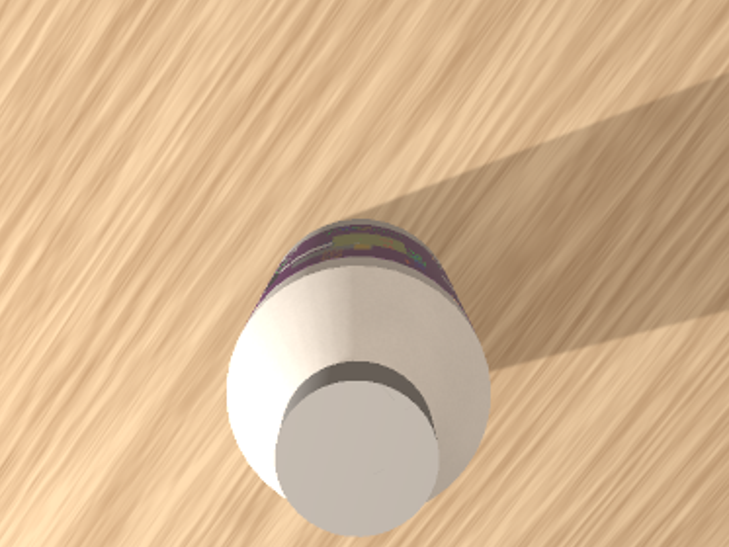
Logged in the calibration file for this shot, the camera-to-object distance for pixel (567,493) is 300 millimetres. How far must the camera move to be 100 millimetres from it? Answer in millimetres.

200 millimetres

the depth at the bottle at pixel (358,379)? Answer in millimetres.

166 millimetres

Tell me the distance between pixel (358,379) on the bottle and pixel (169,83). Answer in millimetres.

147 millimetres

